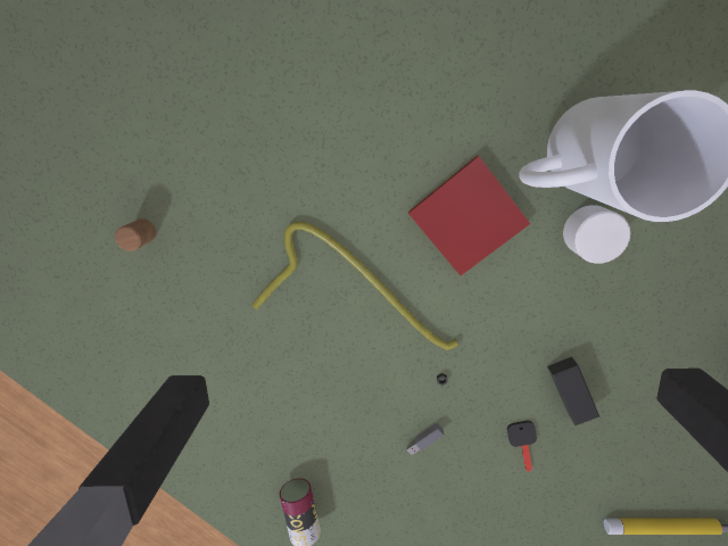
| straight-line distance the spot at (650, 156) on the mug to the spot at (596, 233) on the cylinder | 3 inches |
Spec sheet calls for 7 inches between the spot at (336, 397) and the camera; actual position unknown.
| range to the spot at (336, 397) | 18 inches |
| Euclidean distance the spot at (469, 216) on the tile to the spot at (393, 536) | 15 inches |
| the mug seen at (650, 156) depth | 14 inches |
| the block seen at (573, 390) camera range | 16 inches |
